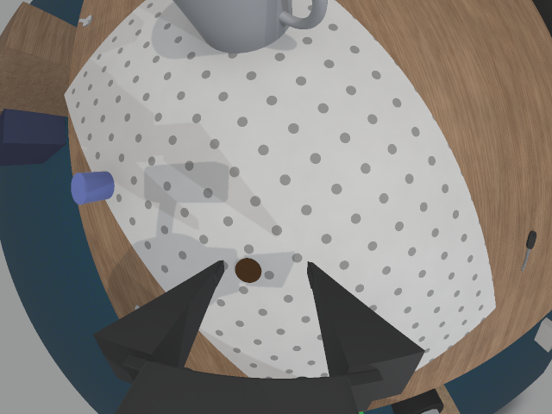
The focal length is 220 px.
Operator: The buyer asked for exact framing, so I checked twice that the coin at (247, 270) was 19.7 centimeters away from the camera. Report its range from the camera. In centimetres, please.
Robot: 19.7
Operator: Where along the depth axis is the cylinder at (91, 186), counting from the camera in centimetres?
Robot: 16.6
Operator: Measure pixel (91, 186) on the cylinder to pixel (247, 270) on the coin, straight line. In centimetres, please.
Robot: 17.5
